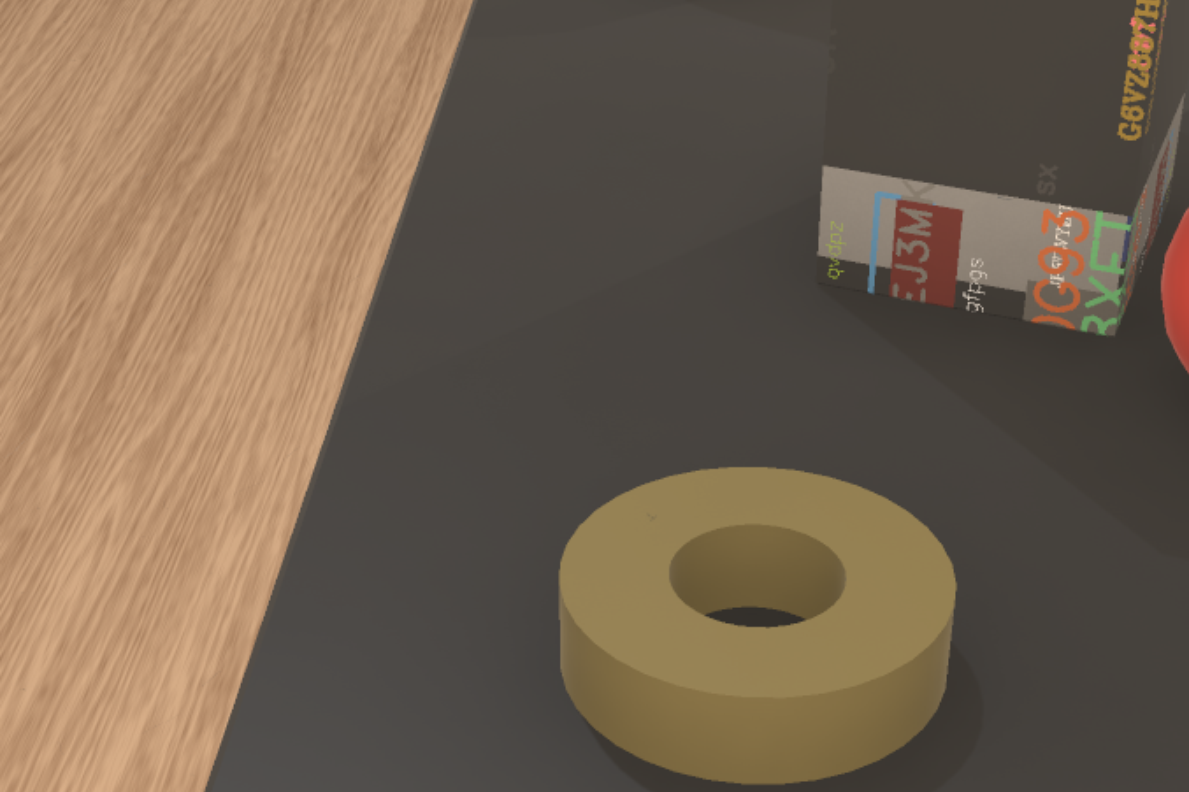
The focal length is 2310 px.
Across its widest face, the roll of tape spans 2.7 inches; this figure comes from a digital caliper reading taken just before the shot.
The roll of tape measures 2.7 inches across.
